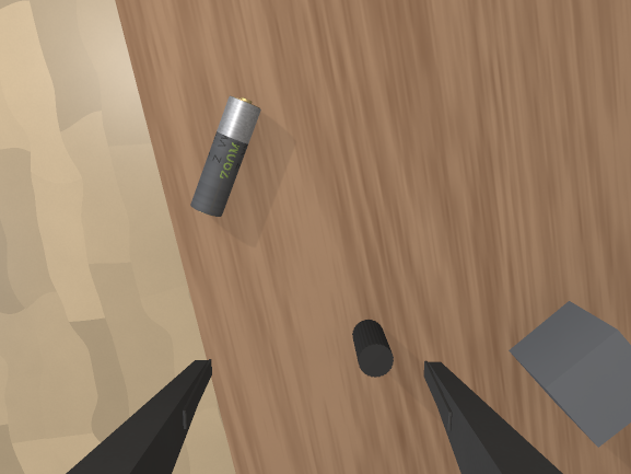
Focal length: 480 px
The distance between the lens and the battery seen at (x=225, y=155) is 7.9 in.
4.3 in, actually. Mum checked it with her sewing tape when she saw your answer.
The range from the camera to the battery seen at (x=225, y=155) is 4.3 in.
